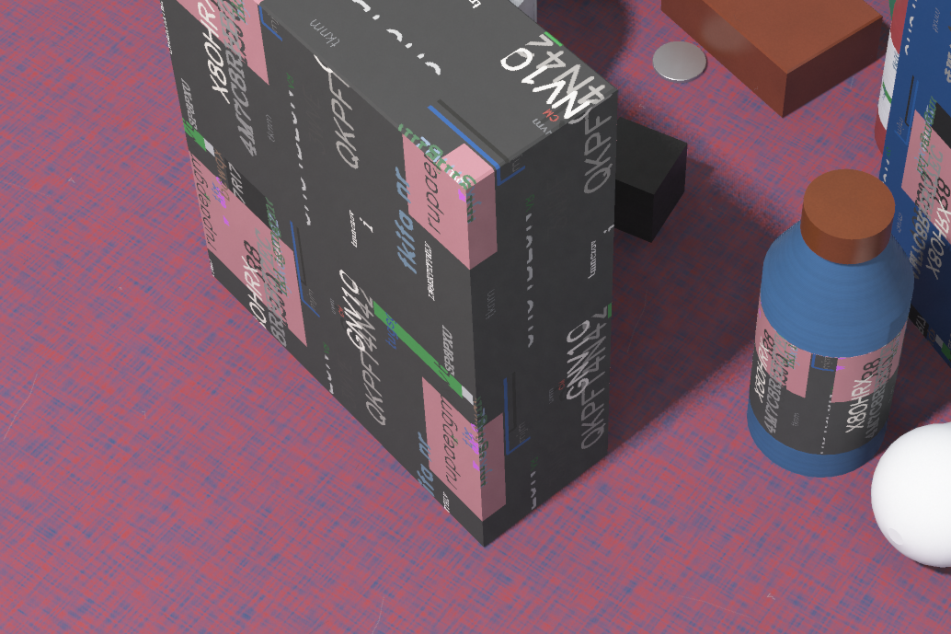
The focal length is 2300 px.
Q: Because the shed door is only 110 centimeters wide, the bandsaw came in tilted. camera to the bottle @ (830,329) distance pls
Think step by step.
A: Physical span ≈ 5.0 cm
Edge pixels: (758, 313), (904, 332)
Apparent span = √((904 − 758)² + (332 − 313)²) = 147 px
Depth = focal length × physical span ÷ apparent span = 2300 × 5.0 ÷ 147 = 78.2 cm
